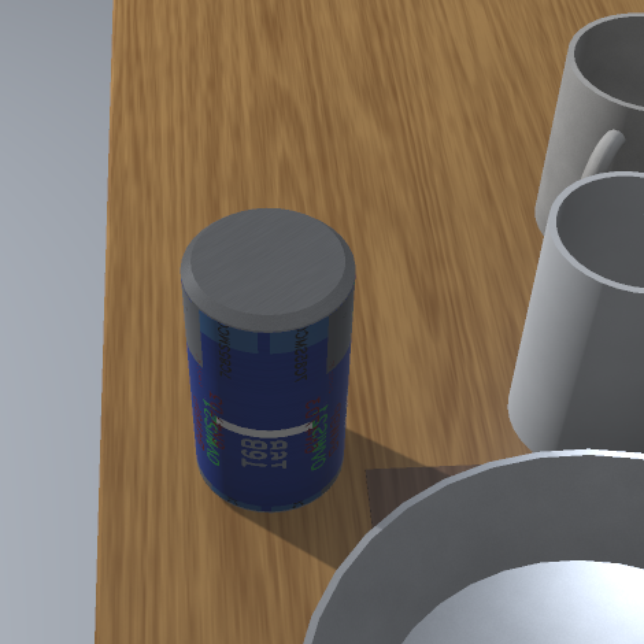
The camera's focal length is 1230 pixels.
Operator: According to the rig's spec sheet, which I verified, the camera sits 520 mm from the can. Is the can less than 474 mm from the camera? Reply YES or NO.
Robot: NO
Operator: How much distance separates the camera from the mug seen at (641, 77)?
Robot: 727 mm
